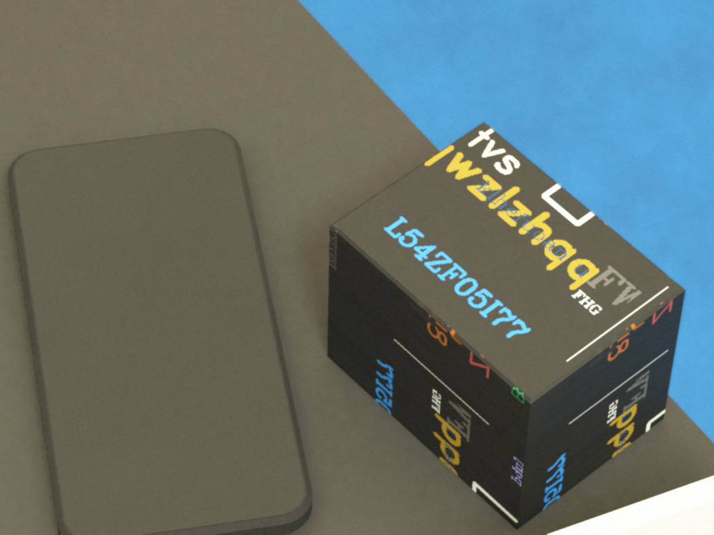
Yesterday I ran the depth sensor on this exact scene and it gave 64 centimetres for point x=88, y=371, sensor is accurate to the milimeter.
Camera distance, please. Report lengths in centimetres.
64 centimetres
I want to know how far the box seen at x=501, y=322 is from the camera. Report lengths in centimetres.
60 centimetres
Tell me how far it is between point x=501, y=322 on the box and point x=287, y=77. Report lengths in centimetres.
12.5 centimetres
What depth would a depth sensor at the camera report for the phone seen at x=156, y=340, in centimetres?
64.6 centimetres
